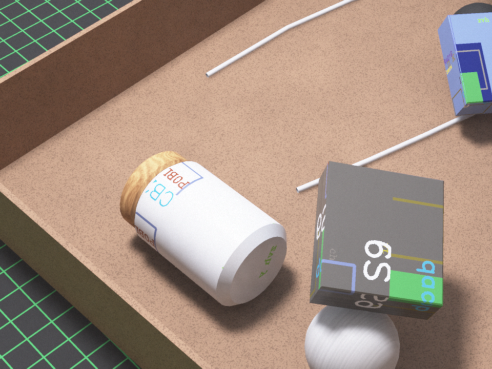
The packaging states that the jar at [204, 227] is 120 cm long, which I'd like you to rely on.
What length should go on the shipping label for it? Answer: I think there's been a mix-up: it looks like 115 millimetres, not 120 cm.
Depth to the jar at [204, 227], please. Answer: about 587 millimetres
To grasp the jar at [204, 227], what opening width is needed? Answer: about 61 millimetres
